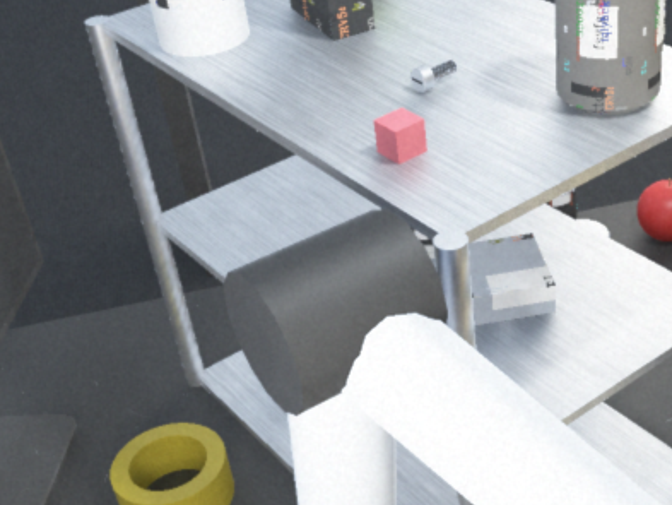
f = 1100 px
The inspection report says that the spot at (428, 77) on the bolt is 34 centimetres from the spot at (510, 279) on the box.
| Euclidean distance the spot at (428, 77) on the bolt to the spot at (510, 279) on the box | 34 centimetres |
